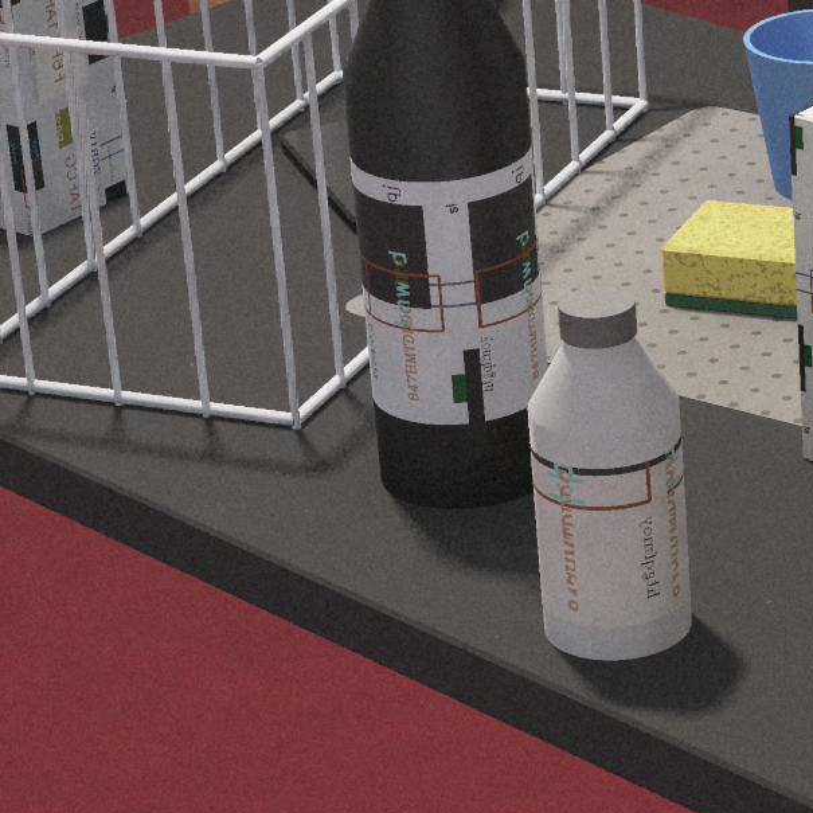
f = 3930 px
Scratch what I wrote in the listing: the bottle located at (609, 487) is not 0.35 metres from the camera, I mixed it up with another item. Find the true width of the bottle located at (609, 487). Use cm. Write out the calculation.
Distance ≈ 153.1 cm
Edge pixels: (532, 478), (682, 468)
Span in the image = √((682 − 532)² + (478 − 468)²) = 150 px
Physical span = distance × span in the image ÷ focal length = 153.1 × 150 ÷ 3930 = 5.8 cm
